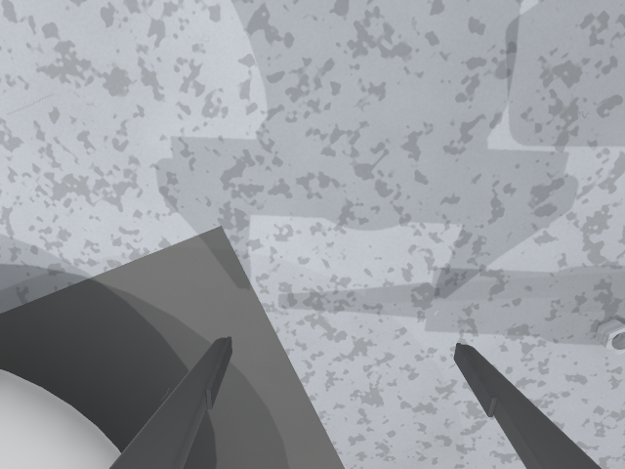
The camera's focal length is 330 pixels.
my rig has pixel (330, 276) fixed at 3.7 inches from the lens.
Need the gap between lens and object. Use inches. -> 3.7 inches
